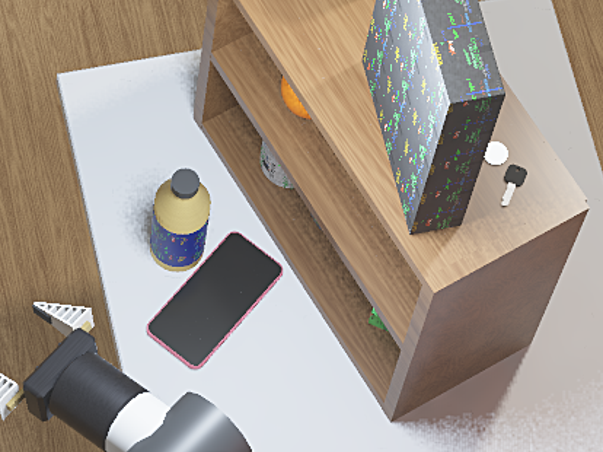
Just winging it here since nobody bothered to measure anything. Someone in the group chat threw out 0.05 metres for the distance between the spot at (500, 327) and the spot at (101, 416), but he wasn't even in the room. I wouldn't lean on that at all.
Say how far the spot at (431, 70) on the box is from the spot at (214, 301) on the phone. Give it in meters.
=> 0.65 metres
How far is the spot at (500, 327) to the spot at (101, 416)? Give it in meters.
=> 0.46 metres
